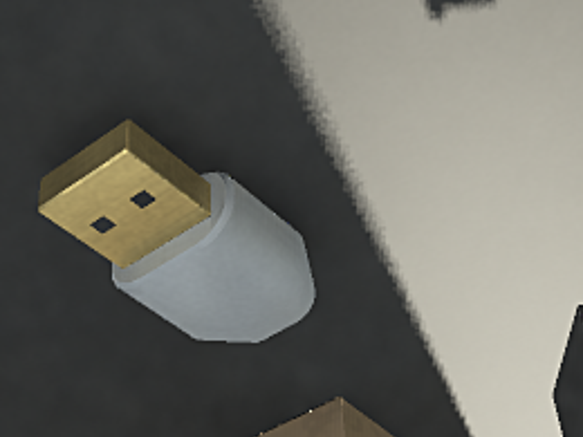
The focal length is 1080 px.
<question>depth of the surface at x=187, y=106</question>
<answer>approximately 10.4 centimeters</answer>
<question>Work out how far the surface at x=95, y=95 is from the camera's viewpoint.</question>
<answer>approximately 10.2 centimeters</answer>
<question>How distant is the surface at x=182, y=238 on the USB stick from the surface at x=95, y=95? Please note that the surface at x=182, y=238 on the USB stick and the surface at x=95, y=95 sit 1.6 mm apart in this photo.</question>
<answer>About 1.6 centimeters, going by the photo. Is 1.6 mm a typo?</answer>
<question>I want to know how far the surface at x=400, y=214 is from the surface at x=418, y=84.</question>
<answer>approximately 1.8 centimeters</answer>
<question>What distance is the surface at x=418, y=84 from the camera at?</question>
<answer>approximately 10.4 centimeters</answer>
